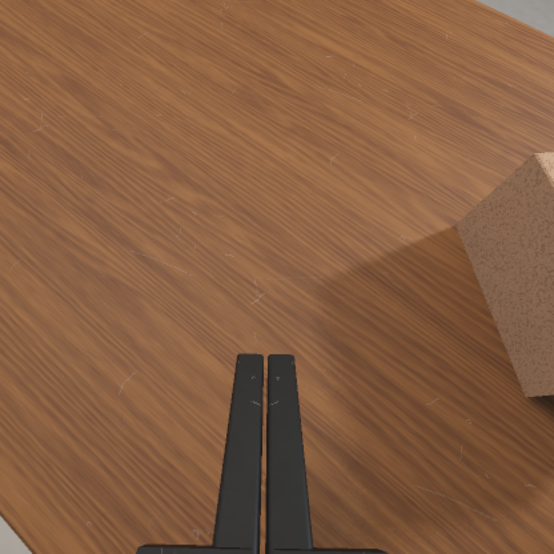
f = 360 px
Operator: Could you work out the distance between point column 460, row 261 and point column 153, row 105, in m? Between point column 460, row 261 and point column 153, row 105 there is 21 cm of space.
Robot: 0.21 m
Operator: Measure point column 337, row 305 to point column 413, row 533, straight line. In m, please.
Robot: Straight line: 0.097 m.
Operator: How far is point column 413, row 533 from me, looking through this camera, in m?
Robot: It's 0.152 m away.
